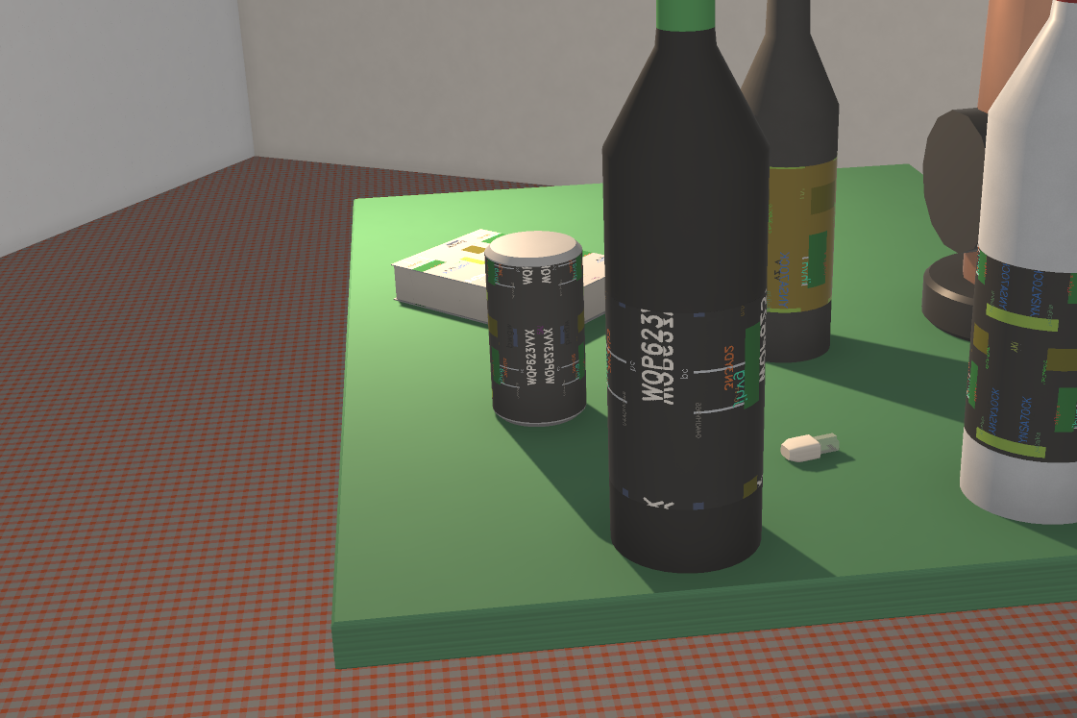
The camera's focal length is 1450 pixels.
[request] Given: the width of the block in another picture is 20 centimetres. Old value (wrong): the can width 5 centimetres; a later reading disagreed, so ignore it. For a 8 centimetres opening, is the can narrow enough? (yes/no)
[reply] Yes.
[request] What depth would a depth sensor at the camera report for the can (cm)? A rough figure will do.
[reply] 96 centimetres.
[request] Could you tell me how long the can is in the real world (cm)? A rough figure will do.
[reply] 13 centimetres.
